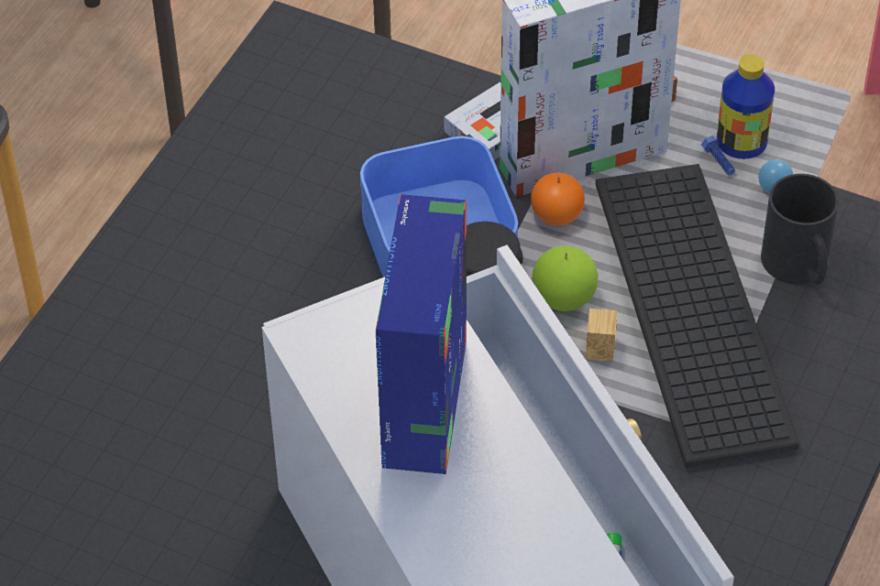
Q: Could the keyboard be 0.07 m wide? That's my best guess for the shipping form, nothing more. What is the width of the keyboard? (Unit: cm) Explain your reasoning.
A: Distance from the camera ≈ 280.8 cm
Opposite edges: (641, 331), (746, 298)
Size in pixels = sqrt((746 - 641)^2 + (331 - 298)^2) = 110 px
Focal length ≈ 2420 px
Physical size = distance from the camera * size in pixels / focal length = 280.8 * 110 / 2420 = 12.8 cm
